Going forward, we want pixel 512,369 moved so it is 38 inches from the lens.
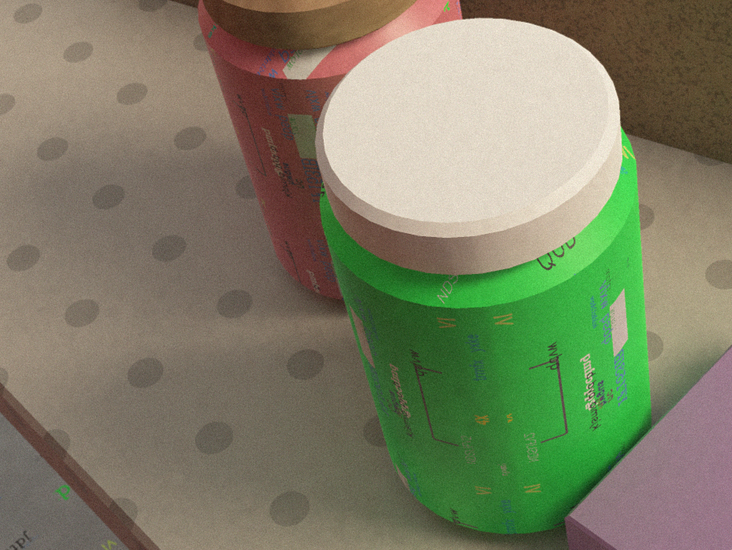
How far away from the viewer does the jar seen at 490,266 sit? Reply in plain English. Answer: The camera depth at the jar seen at 490,266 is 11.8 inches.
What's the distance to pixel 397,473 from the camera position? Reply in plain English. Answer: The distance from the camera to pixel 397,473 is 15.2 inches.
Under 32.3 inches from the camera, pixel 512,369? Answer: yep
